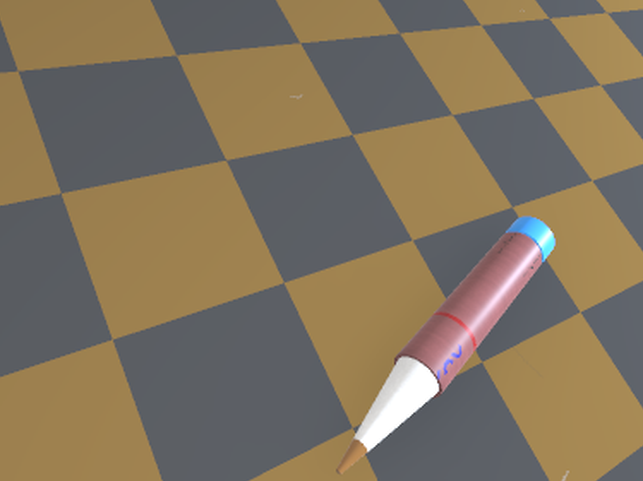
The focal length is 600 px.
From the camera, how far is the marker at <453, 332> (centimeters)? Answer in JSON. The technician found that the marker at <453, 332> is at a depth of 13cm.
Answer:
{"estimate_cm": 13}
